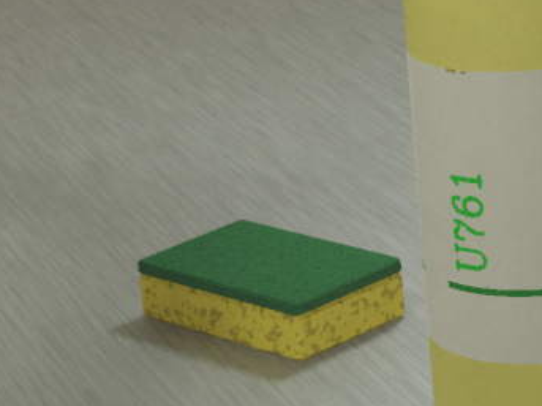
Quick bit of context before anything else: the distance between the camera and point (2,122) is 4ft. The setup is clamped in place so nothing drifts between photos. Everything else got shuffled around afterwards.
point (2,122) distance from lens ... 4ft
